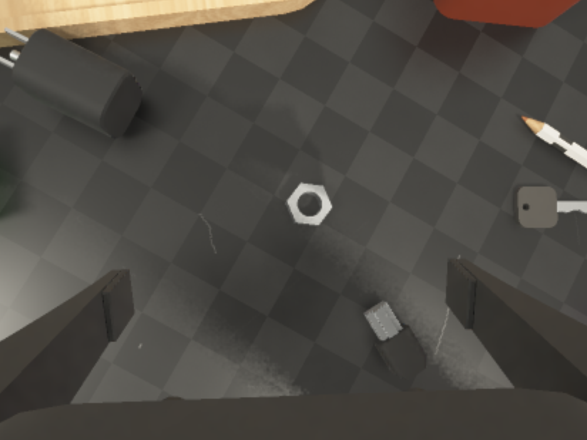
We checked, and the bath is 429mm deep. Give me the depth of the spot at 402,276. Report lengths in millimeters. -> 241
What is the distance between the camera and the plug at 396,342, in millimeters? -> 225
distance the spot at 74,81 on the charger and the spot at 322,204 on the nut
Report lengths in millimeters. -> 121
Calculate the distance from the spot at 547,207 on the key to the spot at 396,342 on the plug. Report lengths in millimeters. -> 110
